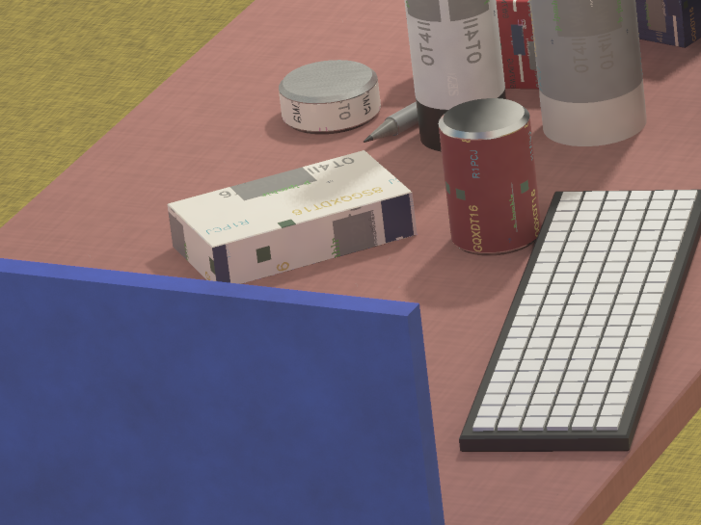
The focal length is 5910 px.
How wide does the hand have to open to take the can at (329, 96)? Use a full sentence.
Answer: For the can at (329, 96), the width is 0.08 metres.
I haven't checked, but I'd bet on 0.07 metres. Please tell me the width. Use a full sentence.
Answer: Measured across, the can at (329, 96) comes to 0.08 metres.
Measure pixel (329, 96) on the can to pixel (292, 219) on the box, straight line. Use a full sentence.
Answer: The direct distance between pixel (329, 96) on the can and pixel (292, 219) on the box works out to 0.25 metres.
